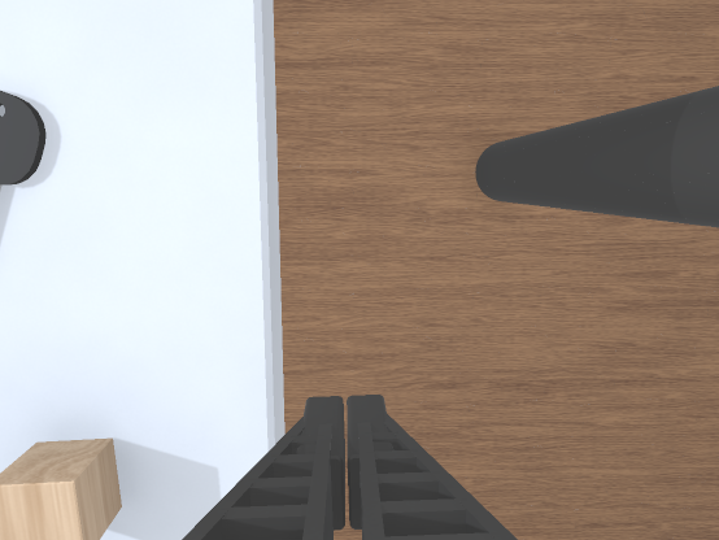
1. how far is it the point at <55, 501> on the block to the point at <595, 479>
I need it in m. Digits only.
0.911
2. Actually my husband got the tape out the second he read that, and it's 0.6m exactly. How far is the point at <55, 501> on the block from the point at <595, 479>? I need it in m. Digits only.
0.6
